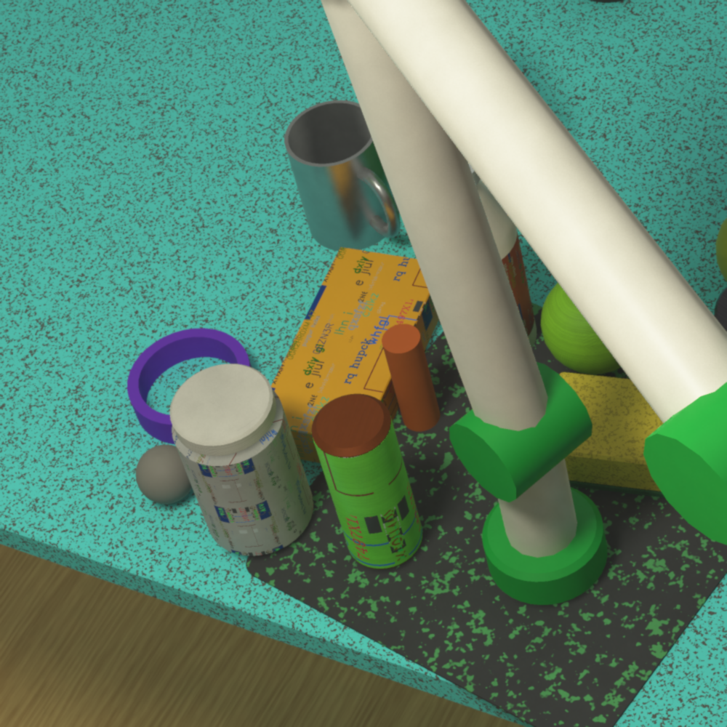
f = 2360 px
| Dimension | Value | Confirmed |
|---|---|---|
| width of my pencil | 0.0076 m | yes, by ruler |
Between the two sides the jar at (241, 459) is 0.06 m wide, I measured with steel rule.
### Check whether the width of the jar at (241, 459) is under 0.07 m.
yep

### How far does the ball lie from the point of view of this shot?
about 1.32 m

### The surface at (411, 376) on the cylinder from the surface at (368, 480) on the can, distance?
about 0.1 m

